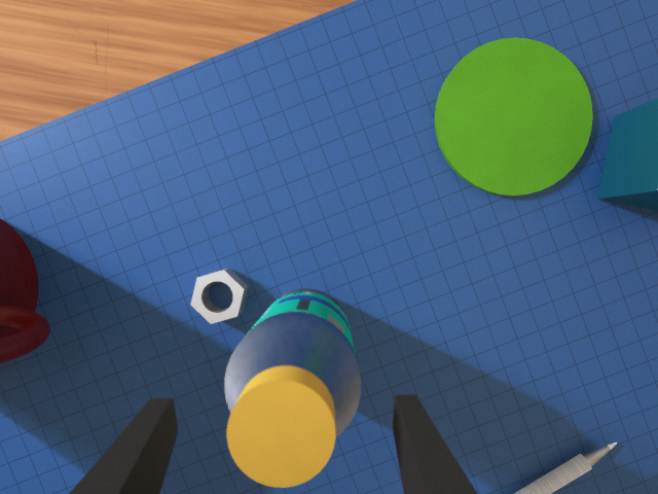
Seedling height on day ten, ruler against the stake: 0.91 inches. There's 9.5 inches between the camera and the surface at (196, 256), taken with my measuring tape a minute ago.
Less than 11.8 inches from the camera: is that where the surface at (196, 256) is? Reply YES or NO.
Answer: YES.
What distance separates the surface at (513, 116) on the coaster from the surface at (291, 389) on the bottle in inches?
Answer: 7.6 inches.
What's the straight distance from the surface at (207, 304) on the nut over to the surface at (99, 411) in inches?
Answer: 3.5 inches.
